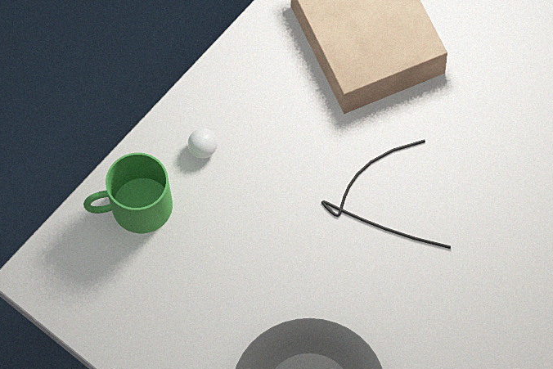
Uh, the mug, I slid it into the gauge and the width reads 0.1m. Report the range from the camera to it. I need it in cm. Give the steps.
Physical size ≈ 10.0 cm, as given
Opposite edges: (106, 177), (172, 208)
Apparent size = √((172 − 106)² + (208 − 177)²) = 73 px
Focal length ≈ 2050 px
Distance from the camera = focal length × physical size ÷ apparent size = 2050 × 10.0 ÷ 73 = 280.8 cm
